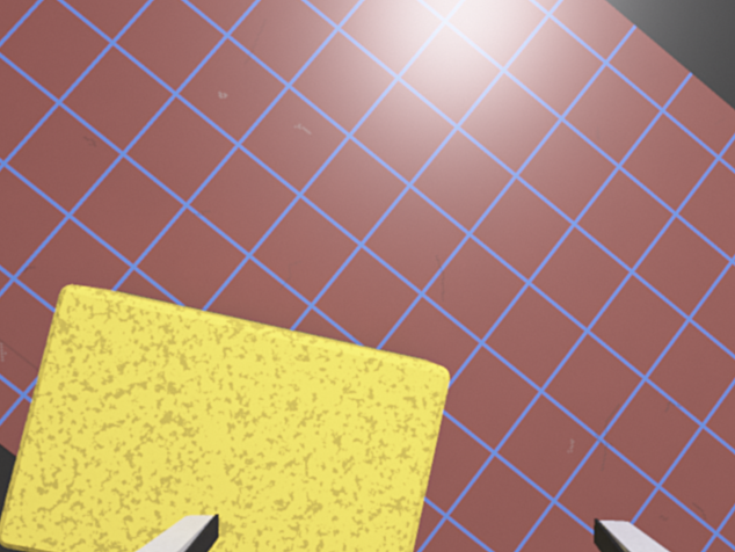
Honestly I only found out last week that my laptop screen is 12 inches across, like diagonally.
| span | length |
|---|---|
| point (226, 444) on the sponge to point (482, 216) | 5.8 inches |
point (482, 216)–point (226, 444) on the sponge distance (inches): 5.8
